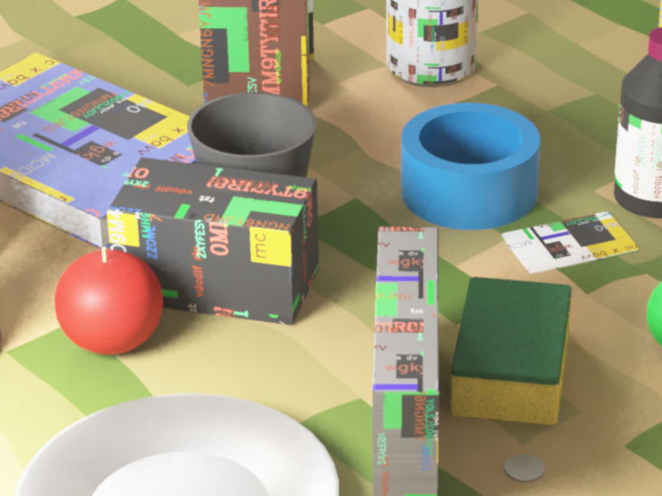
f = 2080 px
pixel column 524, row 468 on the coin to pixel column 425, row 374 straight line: 0.11 metres
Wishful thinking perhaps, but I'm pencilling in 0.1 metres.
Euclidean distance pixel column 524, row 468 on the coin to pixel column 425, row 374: 0.11 metres
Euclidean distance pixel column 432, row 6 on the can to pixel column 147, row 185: 0.33 metres
